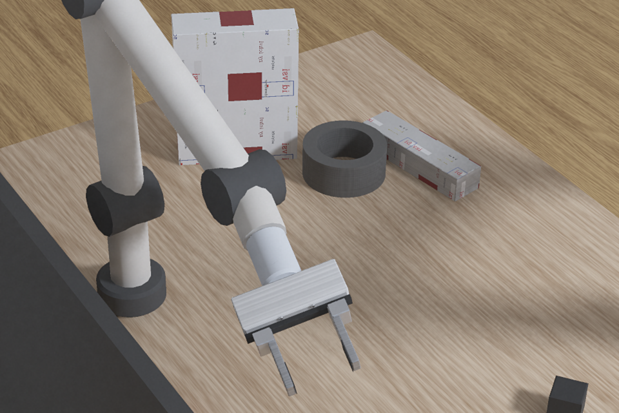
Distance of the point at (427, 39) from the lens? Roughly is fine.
3.9m.
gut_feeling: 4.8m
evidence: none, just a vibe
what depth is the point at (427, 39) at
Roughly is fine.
3.9m.
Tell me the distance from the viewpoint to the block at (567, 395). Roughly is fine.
1.6m.
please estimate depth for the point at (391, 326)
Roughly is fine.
1.8m.
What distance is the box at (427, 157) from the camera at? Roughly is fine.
2m.
